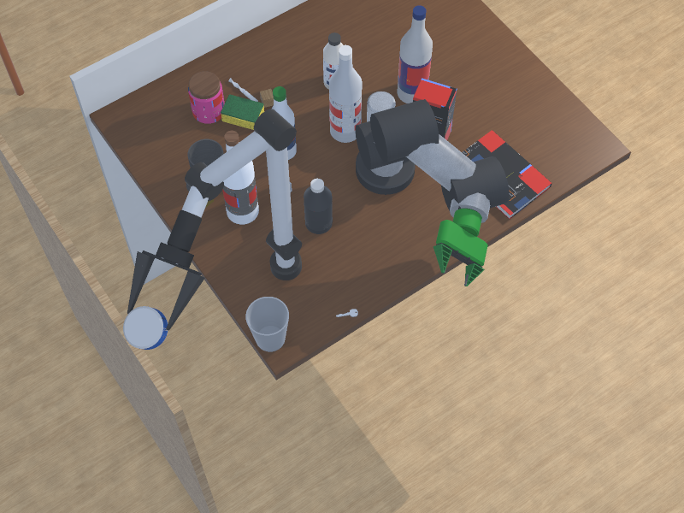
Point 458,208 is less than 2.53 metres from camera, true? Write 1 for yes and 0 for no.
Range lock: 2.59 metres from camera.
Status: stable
0

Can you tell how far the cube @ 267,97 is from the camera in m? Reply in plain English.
The camera is 2.97 metres from the cube @ 267,97.

